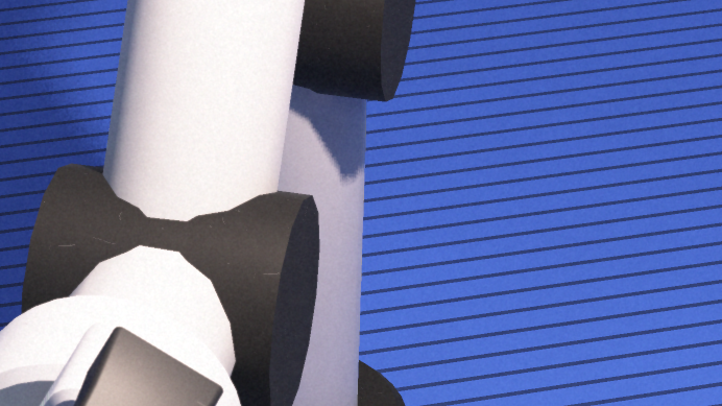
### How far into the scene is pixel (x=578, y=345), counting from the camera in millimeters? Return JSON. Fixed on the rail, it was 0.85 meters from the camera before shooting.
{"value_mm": 850}

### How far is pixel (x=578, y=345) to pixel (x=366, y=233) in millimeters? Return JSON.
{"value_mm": 79}

